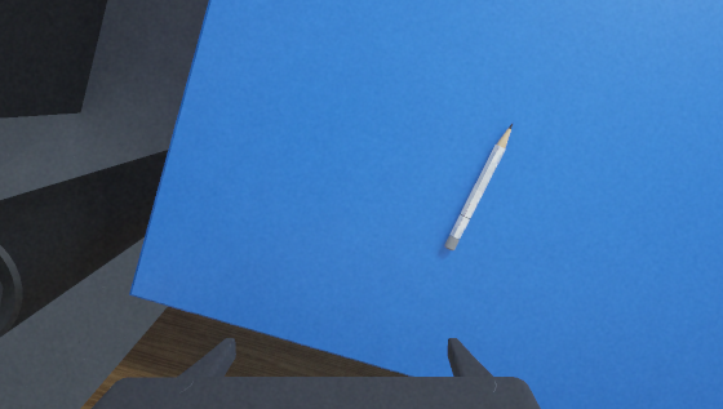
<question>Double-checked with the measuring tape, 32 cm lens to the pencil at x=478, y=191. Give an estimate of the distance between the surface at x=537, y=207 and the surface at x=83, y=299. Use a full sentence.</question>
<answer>In the real scene, the surface at x=537, y=207 and the surface at x=83, y=299 are separated by 85 cm, point to point.</answer>
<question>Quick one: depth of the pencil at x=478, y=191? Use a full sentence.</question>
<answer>The distance between the lens and the pencil at x=478, y=191 is 32 cm.</answer>
